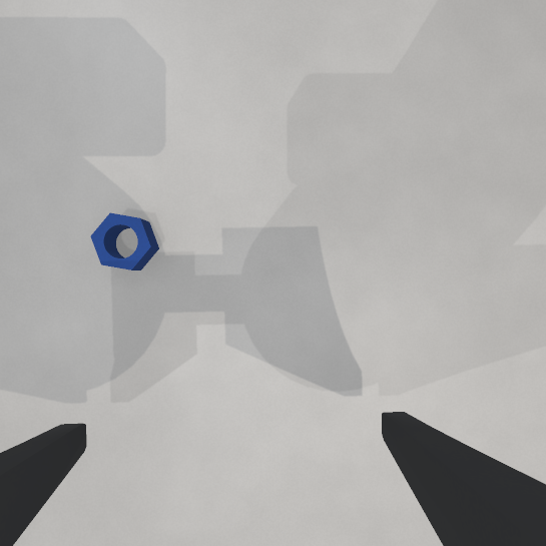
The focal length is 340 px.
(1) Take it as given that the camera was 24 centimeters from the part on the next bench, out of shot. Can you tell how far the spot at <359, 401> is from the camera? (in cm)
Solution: Maybe 13.6 centimeters.
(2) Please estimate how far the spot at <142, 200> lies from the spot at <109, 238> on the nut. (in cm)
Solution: Close to 2 centimeters.
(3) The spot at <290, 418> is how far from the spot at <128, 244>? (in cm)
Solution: Around 9.4 centimeters.
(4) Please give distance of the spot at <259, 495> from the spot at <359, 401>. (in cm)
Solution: Around 5.5 centimeters.
